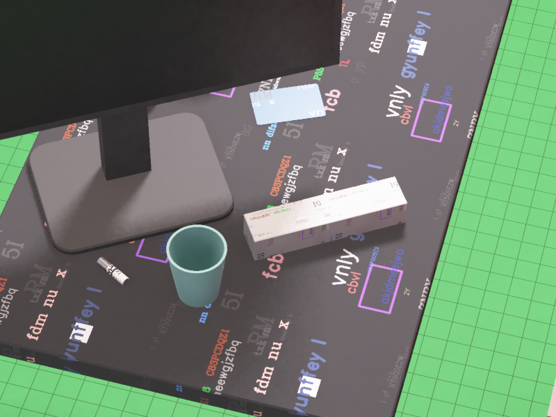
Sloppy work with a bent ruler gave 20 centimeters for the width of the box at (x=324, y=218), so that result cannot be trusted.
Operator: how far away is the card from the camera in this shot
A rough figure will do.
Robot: 245 centimeters
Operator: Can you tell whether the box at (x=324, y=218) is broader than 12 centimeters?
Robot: no
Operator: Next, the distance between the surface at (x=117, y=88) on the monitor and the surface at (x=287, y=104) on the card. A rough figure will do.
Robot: 29 centimeters
